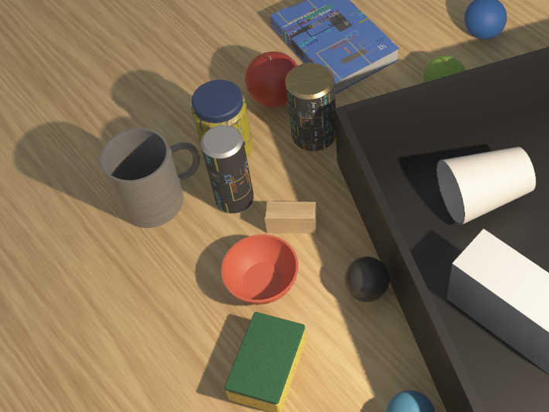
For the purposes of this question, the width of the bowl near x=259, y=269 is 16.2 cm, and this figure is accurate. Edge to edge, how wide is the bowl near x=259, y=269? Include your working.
Actual size = 16.2 cm (given)
Answer: 16.2 cm
